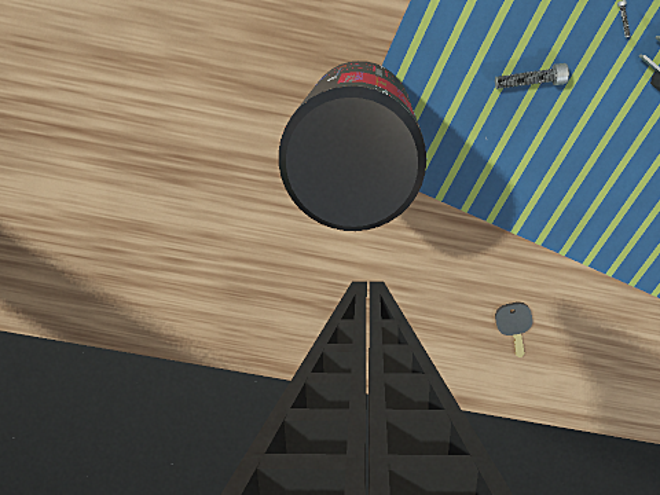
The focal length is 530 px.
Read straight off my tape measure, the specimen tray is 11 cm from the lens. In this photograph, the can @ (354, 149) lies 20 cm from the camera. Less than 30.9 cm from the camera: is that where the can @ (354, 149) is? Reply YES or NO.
YES
